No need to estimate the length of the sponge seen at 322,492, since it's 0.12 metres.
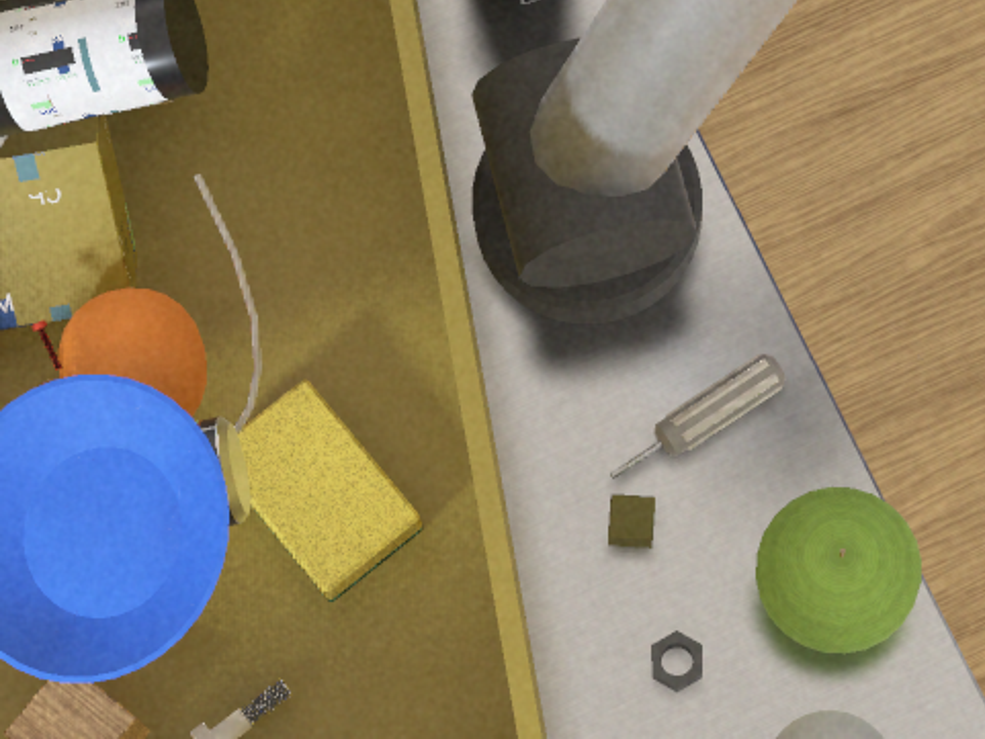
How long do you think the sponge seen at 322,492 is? 0.12 metres
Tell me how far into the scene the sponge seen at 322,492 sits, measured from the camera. ~2.2 metres
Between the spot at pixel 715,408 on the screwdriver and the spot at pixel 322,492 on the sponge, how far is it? ~0.25 metres
